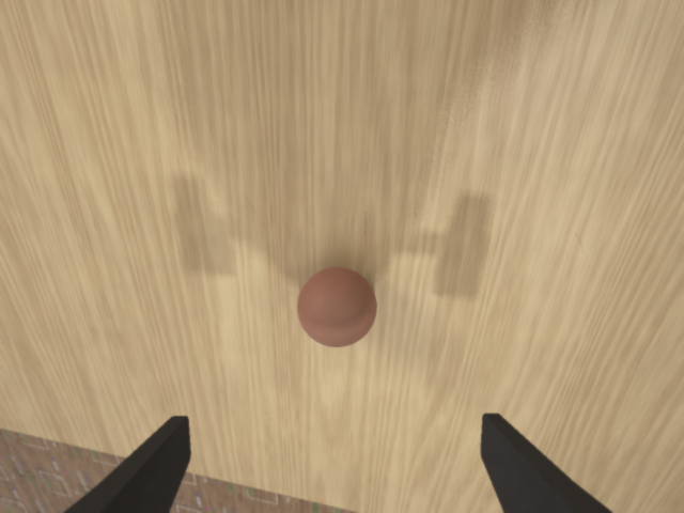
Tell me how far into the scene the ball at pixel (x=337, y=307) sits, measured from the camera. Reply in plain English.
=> I'd say 25.1 centimetres.
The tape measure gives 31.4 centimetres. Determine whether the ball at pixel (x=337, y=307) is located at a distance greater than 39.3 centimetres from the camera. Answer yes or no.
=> no
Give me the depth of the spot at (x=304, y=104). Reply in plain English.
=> That's 30.5 centimetres.
